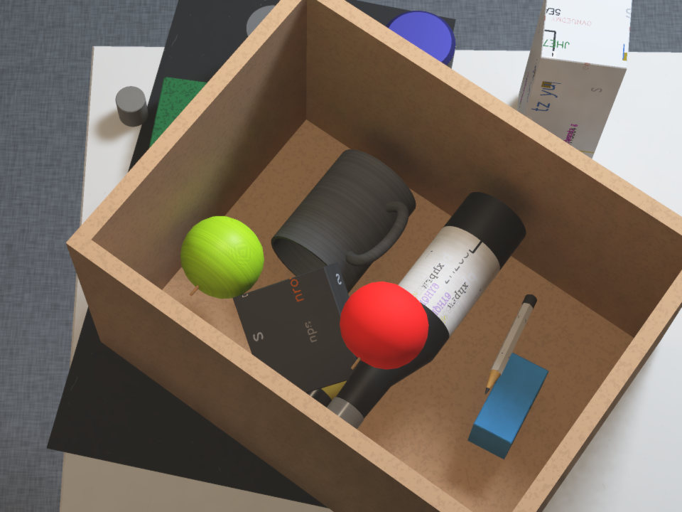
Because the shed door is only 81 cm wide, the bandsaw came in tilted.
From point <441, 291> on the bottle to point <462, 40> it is 120 cm.
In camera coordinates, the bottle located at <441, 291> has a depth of 124 cm.
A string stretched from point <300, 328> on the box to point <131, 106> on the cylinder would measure 30 cm.
